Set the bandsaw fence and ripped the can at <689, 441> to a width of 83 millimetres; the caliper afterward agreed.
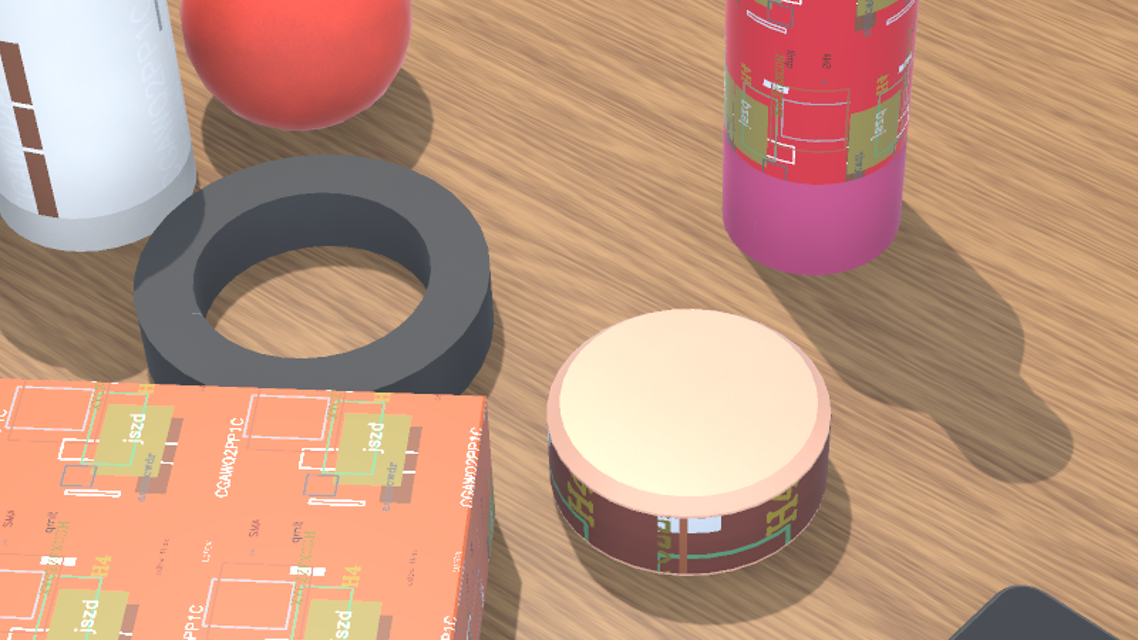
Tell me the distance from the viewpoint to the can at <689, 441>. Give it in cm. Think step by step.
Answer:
Real size: about 8.3 cm (as stated)
Edge pixels: (548, 442), (828, 442)
Size in pixels = 828 - 548 = 280 px
Focal length: about 2680 px
Depth = focal length * real size / size in pixels = 2680 * 8.3 / 280 = 79.4 cm
